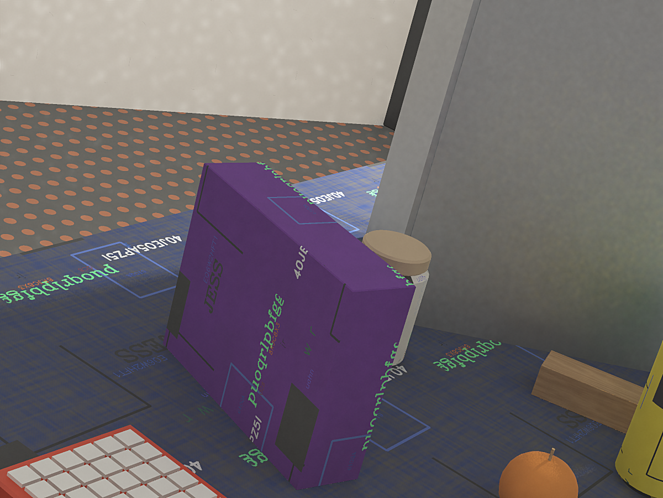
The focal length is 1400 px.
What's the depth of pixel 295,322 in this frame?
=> 102.9 cm from the camera.
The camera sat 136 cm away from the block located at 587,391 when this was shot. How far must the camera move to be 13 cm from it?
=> That would be 123 cm.
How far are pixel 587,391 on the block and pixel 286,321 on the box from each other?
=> Straight line: 37.5 cm.
